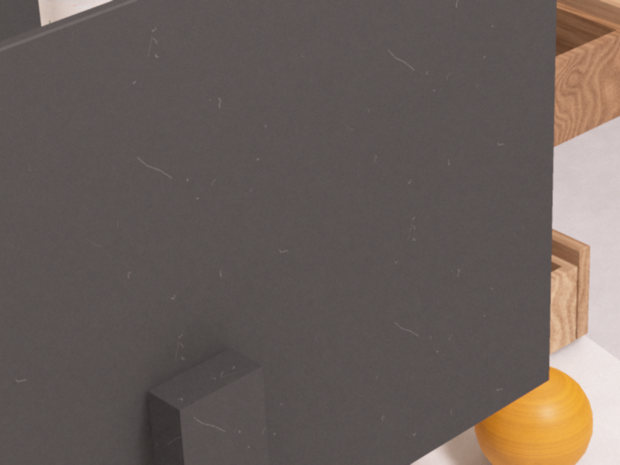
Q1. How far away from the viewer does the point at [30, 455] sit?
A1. around 96.2 centimetres

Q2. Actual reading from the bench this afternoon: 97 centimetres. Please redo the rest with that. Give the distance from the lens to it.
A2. 97 centimetres

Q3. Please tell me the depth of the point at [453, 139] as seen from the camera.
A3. around 111.4 centimetres

